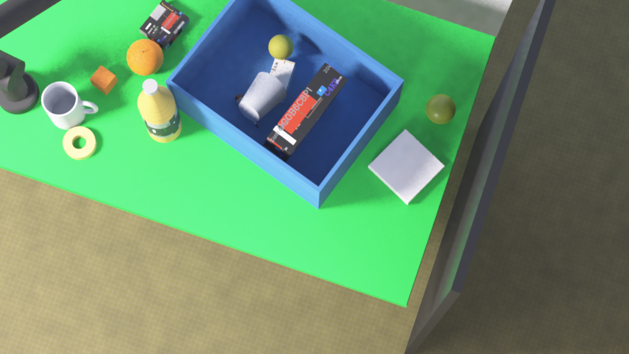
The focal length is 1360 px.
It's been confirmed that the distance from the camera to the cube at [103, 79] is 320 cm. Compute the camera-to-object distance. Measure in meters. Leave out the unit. 3.2
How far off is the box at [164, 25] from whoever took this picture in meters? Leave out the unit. 3.25
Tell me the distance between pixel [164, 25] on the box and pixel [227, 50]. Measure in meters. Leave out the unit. 0.16
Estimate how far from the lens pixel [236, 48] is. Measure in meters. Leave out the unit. 3.26
